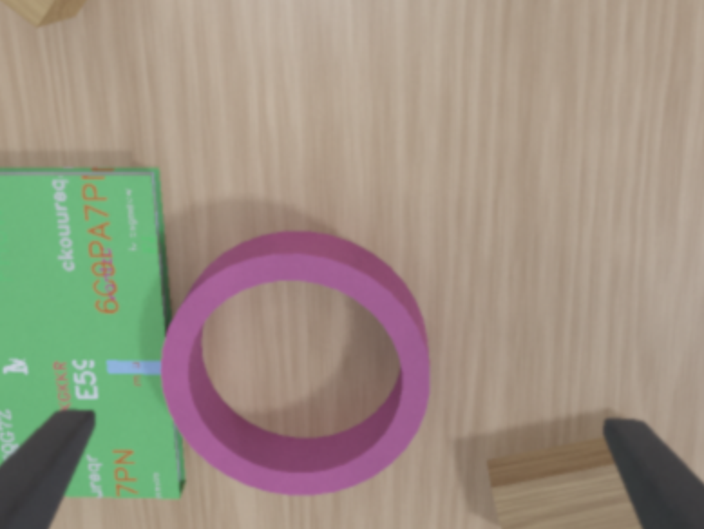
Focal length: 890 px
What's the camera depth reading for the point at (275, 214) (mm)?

The depth is 319 mm.

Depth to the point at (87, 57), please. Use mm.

Approximately 302 mm.

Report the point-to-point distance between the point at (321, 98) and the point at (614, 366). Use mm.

About 147 mm.

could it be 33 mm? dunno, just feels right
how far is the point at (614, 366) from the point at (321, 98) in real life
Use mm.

It comes to 147 mm.

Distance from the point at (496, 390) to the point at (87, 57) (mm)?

Close to 191 mm.

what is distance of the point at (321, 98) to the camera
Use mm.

303 mm.

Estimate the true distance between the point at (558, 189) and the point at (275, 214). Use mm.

About 100 mm, straight-line.

